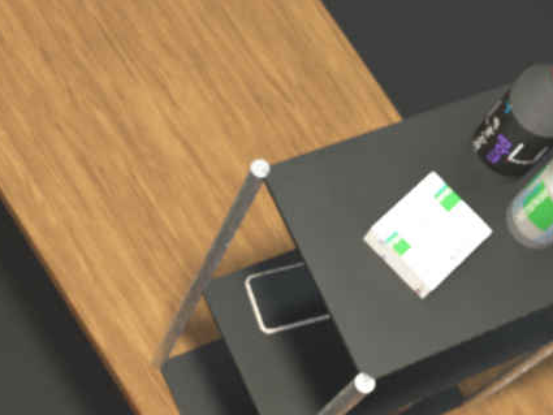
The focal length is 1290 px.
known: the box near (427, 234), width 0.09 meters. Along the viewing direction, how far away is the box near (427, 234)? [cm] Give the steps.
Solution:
True span = 9.0 cm, as given
Edges: (393, 268), (460, 201)
Span in the image = √((460 - 393)² + (268 - 201)²) = 95 px
Distance from the camera = focal length × true span / span in the image = 1290 × 9.0 / 95 = 122.2 cm
